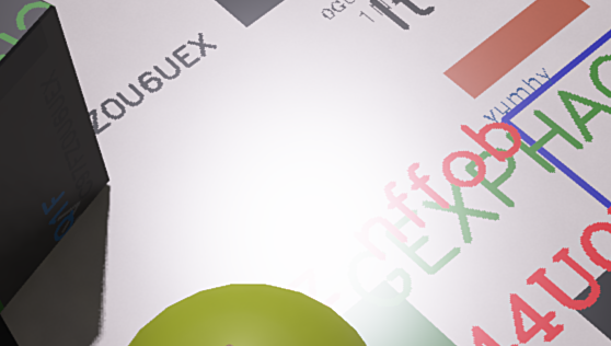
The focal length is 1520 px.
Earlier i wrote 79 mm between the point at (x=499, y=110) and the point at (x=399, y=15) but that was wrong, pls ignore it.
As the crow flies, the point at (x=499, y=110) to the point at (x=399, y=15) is 50 mm.
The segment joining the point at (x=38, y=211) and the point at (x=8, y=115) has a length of 46 mm.
